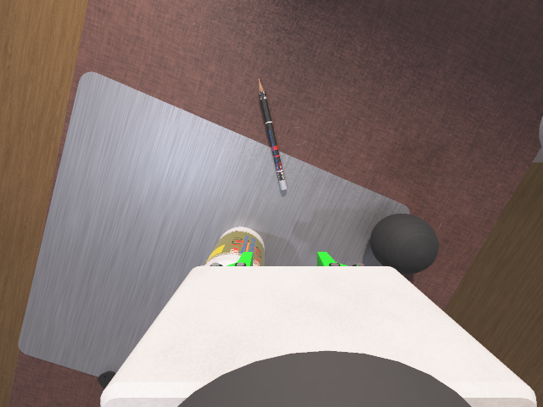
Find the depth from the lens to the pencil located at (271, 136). About 25.9 centimetres from the camera.
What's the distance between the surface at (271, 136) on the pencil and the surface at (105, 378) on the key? About 40.6 centimetres apart.
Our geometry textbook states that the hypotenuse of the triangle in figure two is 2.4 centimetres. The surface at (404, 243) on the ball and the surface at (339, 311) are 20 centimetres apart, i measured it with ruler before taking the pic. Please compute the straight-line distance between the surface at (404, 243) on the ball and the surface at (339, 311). It comes to 20 centimetres.
